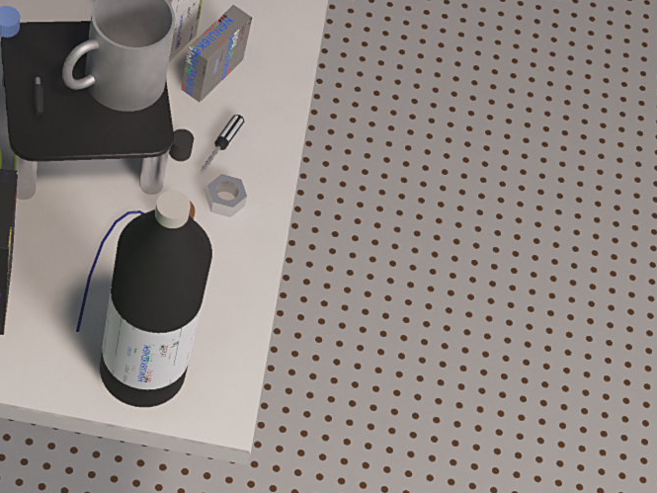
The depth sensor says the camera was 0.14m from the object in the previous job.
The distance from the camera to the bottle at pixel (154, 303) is 1.79m.
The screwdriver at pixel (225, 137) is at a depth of 2.14m.
